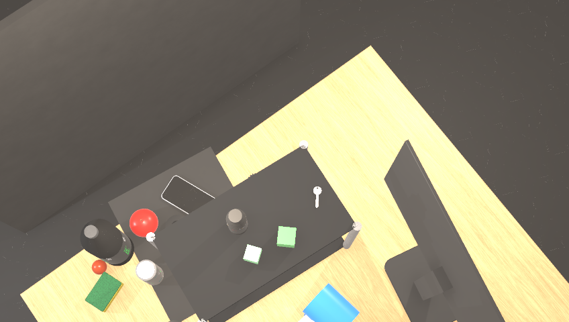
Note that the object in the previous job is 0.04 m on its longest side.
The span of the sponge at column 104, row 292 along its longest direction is 0.09 m.
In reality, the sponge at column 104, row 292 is 0.06 m wide.
